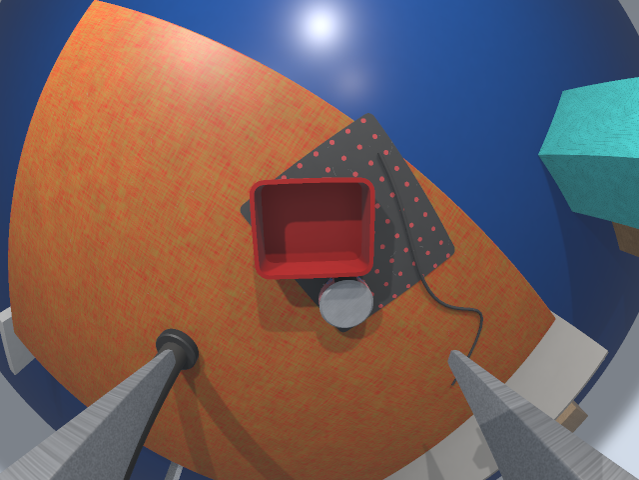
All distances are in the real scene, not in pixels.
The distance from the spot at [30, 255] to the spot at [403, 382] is 38.5 in.
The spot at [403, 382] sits 19 in from the camera.
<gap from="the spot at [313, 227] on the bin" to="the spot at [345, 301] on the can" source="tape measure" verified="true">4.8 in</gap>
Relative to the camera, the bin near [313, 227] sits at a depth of 15.3 in.
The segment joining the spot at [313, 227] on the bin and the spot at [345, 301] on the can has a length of 4.8 in.
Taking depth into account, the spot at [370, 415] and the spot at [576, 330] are 22.6 in apart.
